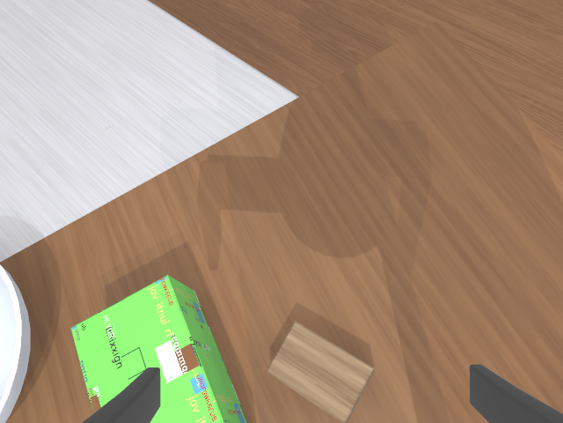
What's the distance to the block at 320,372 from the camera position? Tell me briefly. Estimated at 8.3 in.
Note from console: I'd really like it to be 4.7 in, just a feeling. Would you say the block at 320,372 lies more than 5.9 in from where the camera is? Yes
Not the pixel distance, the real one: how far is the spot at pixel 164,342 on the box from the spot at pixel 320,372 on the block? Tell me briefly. 2.8 in or so.
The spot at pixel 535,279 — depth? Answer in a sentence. That's 8.7 in.
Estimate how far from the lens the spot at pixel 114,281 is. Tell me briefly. Approximately 10.5 in.
